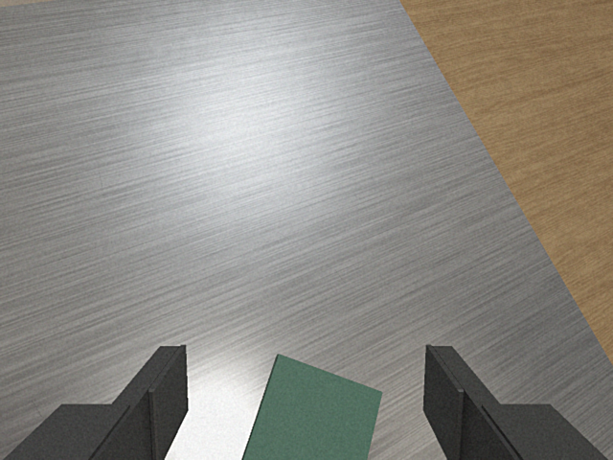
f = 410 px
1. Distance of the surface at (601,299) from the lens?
~147.9 cm
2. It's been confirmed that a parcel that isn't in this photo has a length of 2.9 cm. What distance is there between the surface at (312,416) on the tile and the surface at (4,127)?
~25.8 cm
